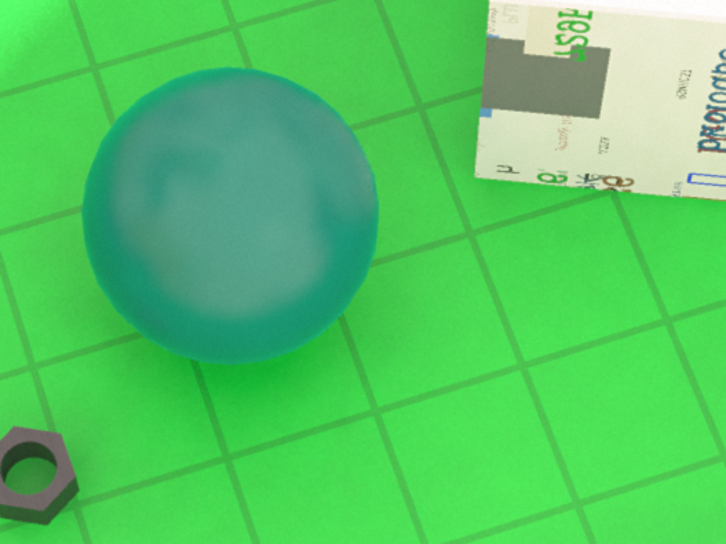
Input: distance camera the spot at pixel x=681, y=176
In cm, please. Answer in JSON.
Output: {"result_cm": 56.6}
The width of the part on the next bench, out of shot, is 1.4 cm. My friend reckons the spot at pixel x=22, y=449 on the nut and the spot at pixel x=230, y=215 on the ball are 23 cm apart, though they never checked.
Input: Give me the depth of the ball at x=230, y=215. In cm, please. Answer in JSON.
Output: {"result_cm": 51.3}
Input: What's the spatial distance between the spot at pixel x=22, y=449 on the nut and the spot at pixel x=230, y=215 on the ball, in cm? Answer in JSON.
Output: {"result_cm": 6.9}
